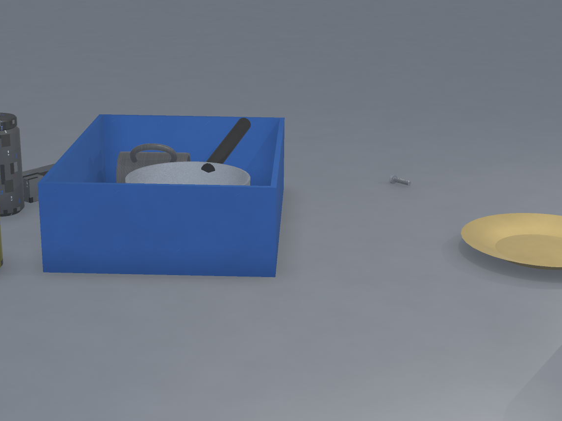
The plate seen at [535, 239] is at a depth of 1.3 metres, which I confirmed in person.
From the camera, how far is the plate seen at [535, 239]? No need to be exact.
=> 1.3 metres
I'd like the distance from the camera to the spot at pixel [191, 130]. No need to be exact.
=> Approx. 1.5 metres
